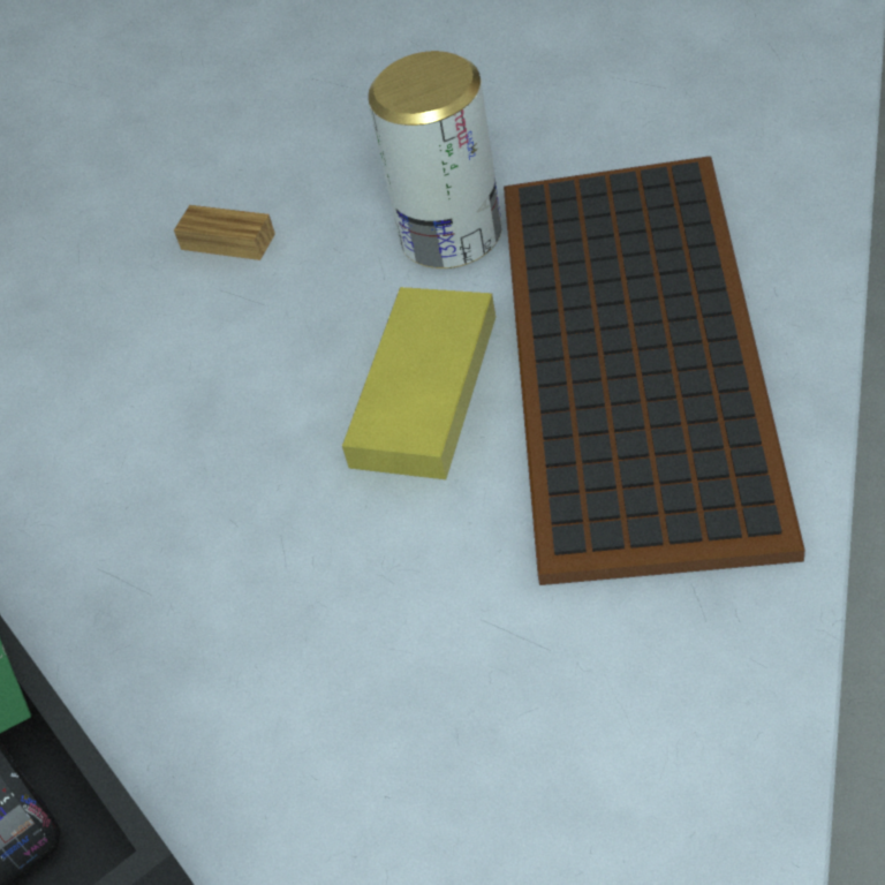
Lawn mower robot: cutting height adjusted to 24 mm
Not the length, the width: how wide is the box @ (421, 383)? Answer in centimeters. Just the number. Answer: 6.1
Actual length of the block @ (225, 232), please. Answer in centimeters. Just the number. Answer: 6.5
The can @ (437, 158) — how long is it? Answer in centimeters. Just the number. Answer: 13.2
